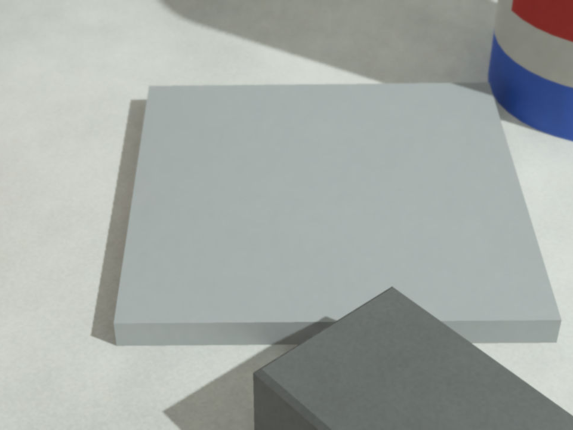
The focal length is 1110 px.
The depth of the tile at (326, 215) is 24 cm.
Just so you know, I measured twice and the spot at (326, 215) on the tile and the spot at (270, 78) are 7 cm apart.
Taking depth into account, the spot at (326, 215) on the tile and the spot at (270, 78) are 7 cm apart.
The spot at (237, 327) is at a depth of 22 cm.
